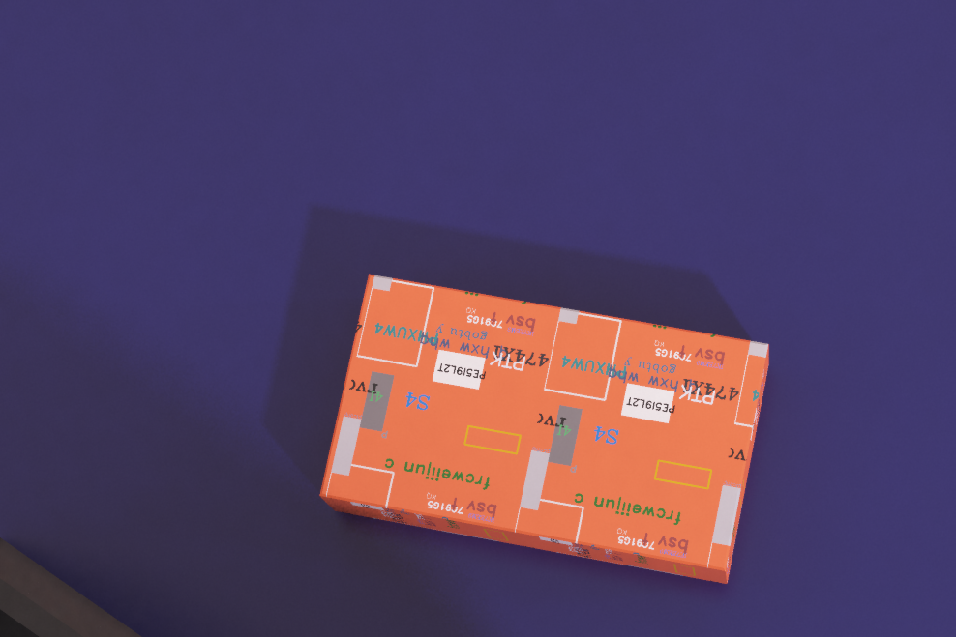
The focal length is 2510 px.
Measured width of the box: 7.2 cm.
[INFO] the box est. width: 7.2 cm.
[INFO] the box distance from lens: 74.1 cm.
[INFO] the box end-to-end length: 12.3 cm.
